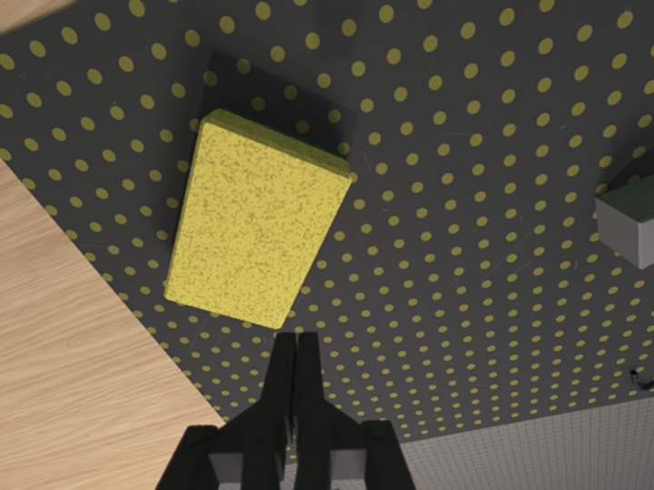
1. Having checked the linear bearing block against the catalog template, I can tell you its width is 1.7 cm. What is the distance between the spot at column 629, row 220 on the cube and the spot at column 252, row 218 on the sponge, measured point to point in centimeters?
20.2 cm.
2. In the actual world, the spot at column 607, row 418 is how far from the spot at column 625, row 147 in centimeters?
180.1 cm.
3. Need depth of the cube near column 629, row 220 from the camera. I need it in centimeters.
18.1 cm.
